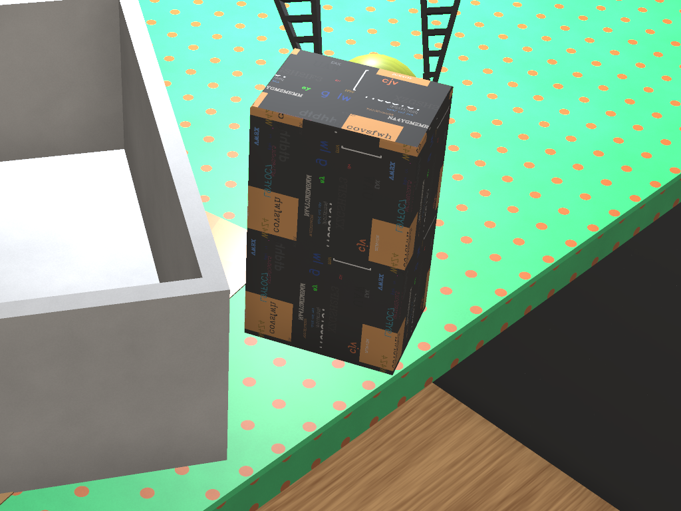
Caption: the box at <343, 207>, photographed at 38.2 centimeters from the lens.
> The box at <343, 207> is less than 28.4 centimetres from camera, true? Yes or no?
No
